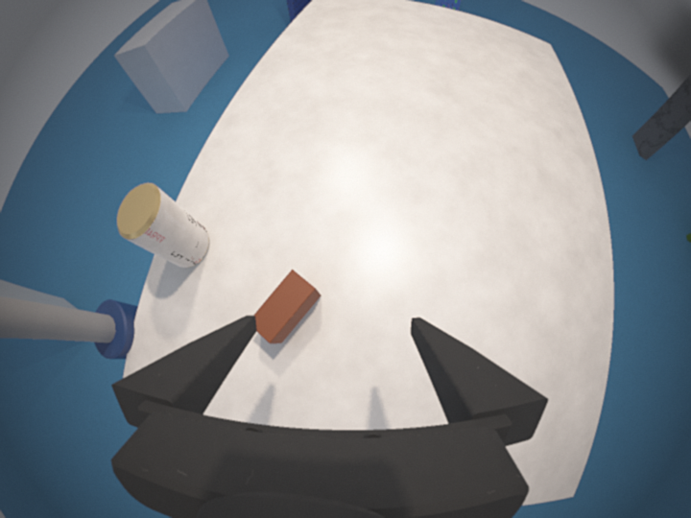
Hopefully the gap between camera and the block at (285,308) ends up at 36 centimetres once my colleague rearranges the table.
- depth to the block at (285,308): 27 centimetres
